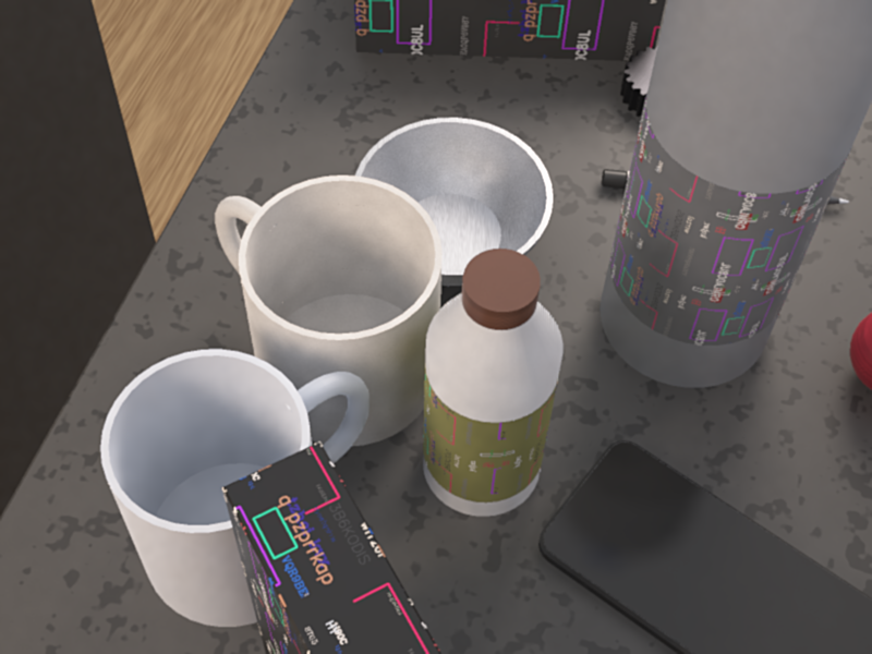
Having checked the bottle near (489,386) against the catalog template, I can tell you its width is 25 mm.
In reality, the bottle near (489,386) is 25 mm wide.
